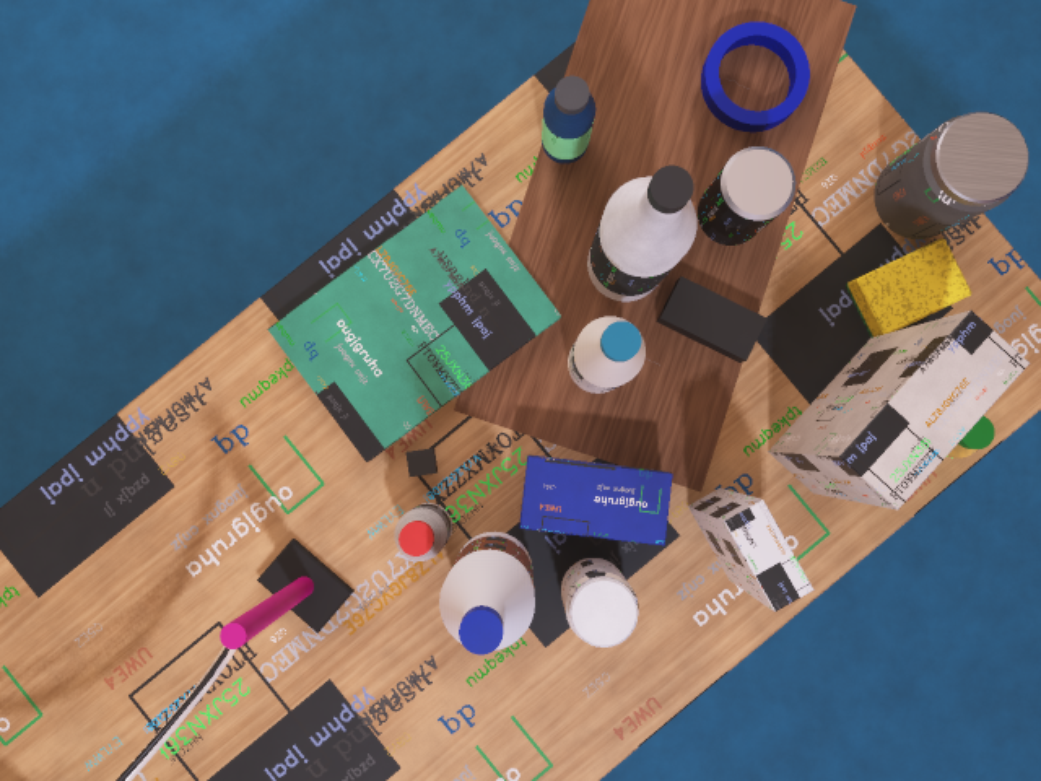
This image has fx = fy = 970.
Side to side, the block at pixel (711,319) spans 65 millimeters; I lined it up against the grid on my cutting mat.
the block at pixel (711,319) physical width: 65 millimeters
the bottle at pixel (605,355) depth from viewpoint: 994 millimeters
